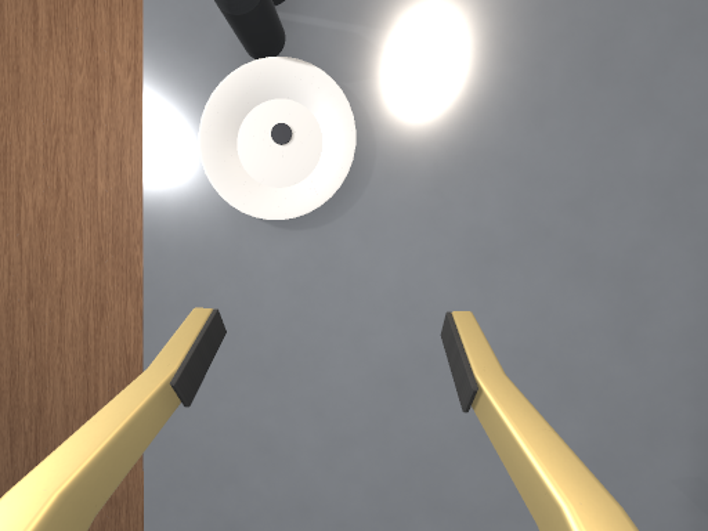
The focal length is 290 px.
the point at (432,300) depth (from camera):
0.33 m
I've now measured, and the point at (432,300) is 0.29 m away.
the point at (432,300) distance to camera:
0.29 m
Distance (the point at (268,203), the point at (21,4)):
1.39 m
